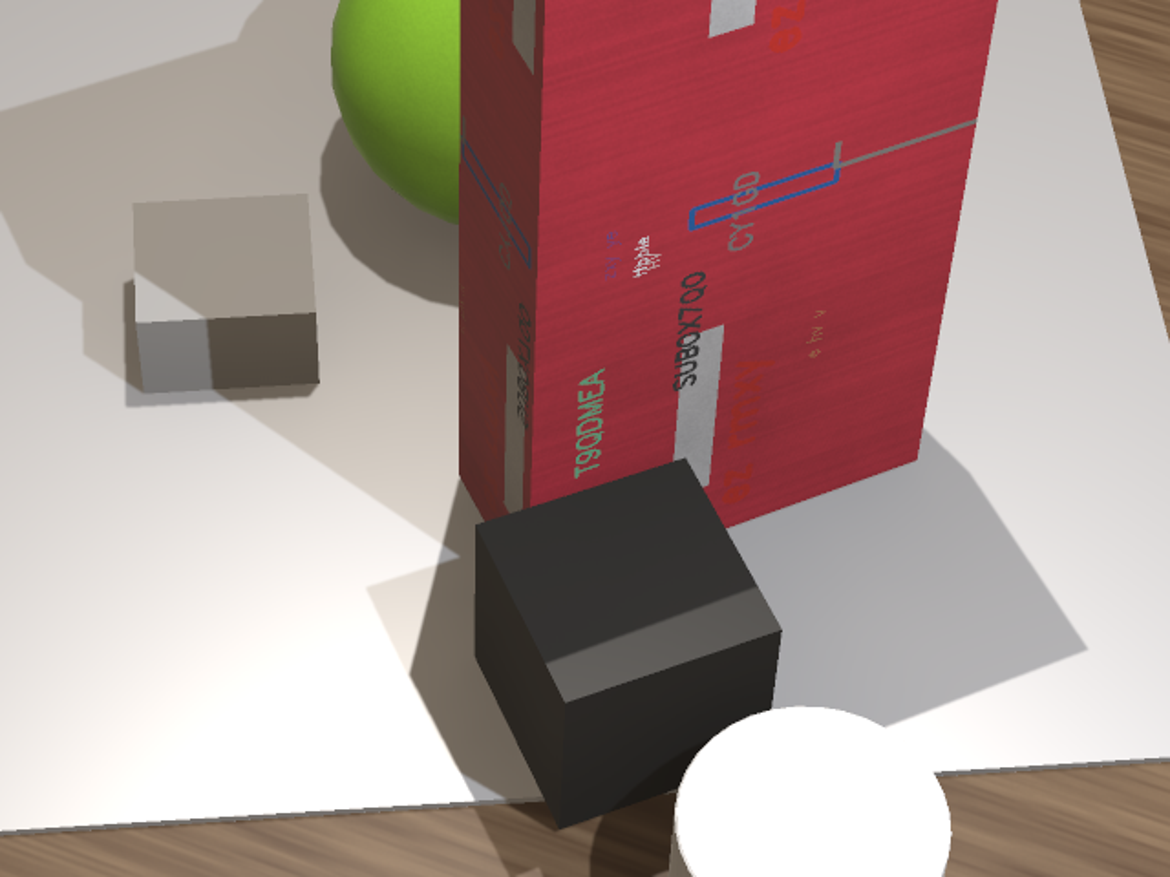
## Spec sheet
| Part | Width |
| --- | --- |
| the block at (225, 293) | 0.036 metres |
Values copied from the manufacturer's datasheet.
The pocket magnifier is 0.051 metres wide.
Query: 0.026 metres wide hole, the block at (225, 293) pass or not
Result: no
